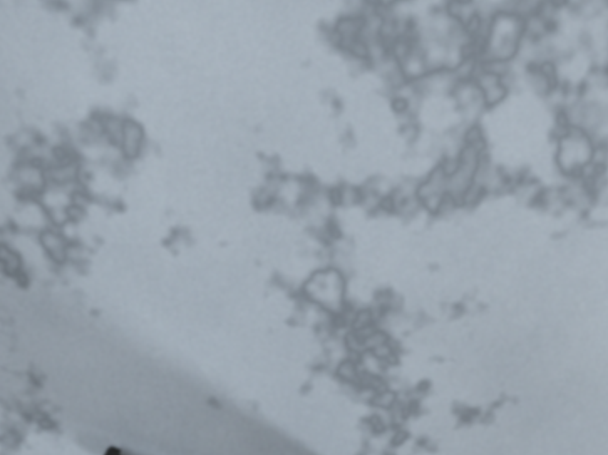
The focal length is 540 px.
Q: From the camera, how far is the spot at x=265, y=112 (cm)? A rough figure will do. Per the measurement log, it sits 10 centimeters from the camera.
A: 10 centimeters, as you mentioned.
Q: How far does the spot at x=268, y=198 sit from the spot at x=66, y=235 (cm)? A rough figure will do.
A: 4 centimeters
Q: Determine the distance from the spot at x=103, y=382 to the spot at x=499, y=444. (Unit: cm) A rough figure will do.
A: It comes to 9 centimeters.
